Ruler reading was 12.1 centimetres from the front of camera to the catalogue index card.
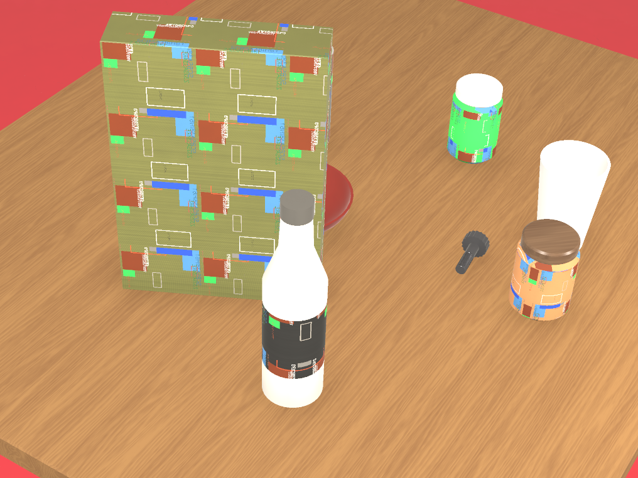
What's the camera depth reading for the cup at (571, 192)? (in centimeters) 131.6 cm.
